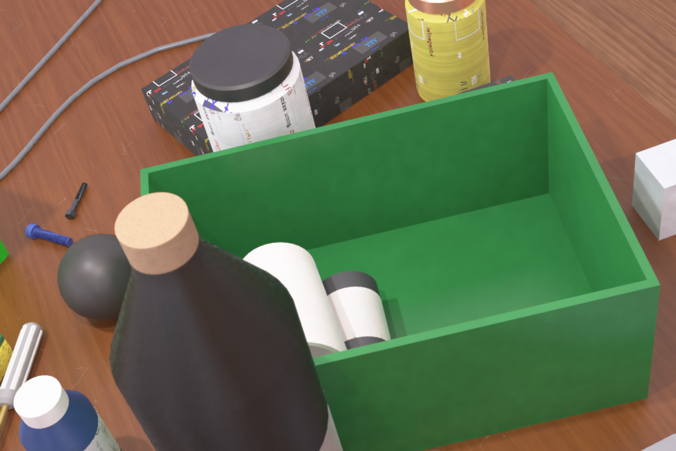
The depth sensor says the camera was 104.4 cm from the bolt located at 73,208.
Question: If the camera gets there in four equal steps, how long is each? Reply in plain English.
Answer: It works out to 26.1 cm.

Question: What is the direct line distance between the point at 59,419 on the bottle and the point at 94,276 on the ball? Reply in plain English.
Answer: I get 17.3 cm.

